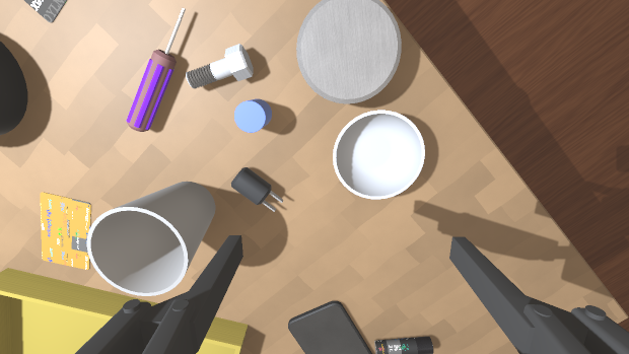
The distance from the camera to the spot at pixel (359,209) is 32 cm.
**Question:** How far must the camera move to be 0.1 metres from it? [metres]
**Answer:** 0.22 metres.

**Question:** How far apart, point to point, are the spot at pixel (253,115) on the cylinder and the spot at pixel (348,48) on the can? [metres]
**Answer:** 0.096 metres.

